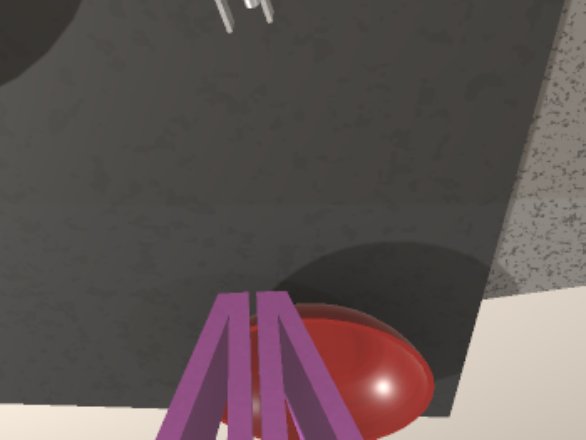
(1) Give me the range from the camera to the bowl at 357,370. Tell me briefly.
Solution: 38.1 cm.
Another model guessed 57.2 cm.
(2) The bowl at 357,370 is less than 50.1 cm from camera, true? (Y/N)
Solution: Y
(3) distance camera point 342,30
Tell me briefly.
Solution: Looks like 24 cm.
